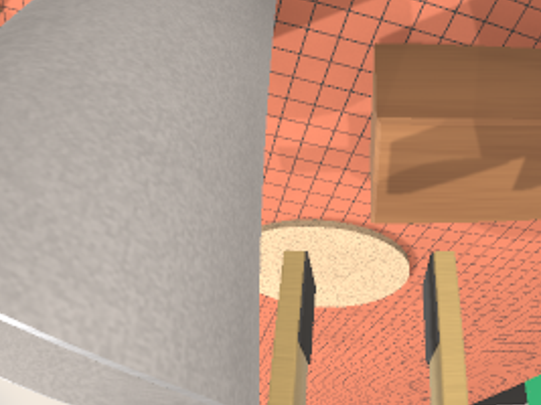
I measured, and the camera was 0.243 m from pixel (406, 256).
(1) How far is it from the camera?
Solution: 0.243 m
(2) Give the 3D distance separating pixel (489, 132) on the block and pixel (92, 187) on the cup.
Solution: 0.103 m
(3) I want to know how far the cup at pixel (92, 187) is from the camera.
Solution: 0.052 m
